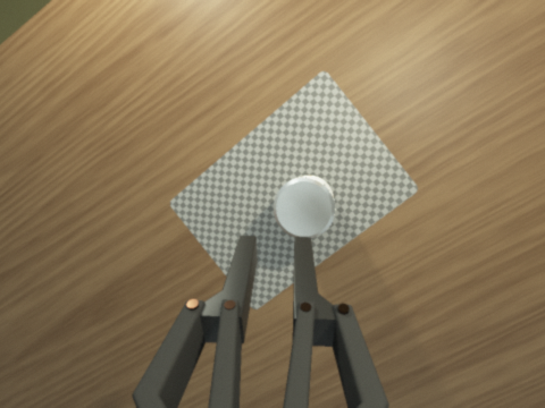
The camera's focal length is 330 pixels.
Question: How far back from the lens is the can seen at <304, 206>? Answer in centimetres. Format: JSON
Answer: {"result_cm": 39.4}

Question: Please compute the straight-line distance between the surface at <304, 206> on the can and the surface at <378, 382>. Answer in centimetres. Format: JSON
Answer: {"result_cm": 29.2}

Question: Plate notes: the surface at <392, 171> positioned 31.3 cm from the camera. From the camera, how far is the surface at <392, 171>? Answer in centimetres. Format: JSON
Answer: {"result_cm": 31.3}

